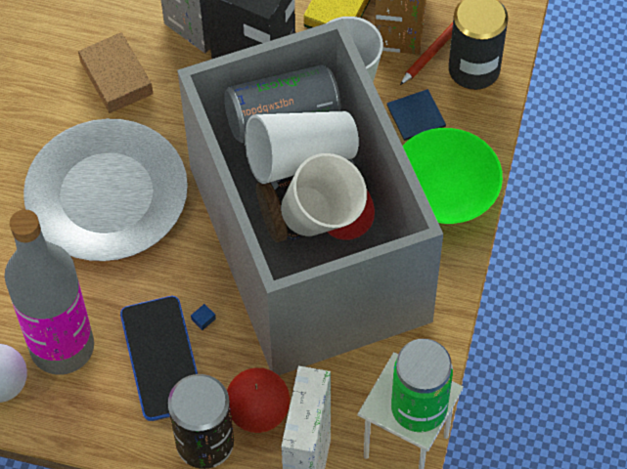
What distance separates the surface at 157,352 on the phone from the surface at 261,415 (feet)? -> roughly 0.5 ft
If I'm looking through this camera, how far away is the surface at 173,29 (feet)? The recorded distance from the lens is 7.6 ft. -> 7.6 ft
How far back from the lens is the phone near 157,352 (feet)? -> roughly 6.9 ft
